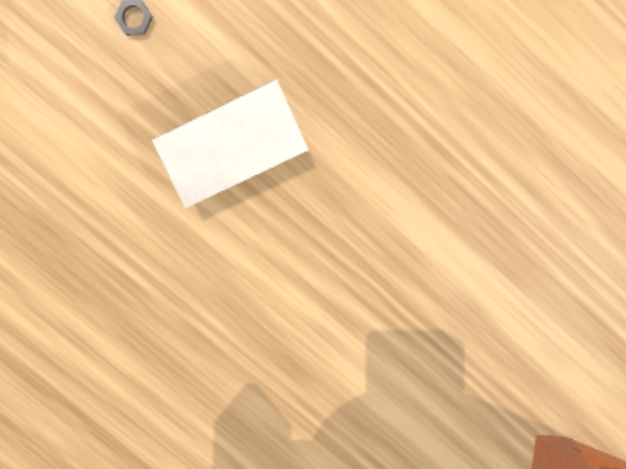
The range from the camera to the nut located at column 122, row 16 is 34.3 cm.
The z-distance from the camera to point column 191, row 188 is 33.5 cm.
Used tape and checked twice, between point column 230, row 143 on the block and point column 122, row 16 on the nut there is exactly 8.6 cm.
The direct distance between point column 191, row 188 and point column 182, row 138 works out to 2.4 cm.
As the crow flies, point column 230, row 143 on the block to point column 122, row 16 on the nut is 8.6 cm.
